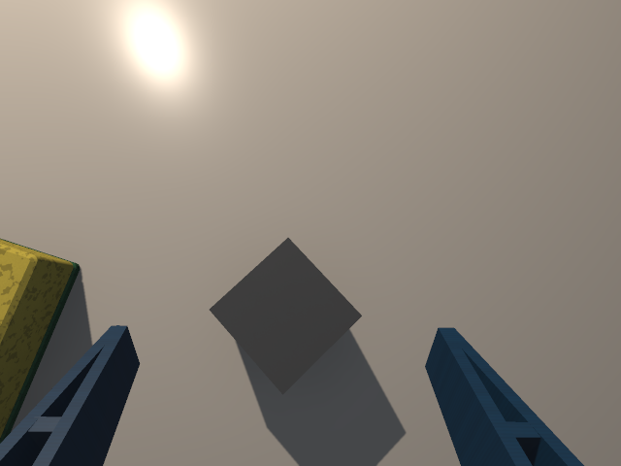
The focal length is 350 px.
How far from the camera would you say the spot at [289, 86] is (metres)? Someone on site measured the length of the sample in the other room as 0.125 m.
0.222 m
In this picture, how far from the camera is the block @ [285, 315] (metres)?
0.149 m
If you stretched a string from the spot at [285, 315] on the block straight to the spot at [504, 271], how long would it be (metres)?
0.138 m
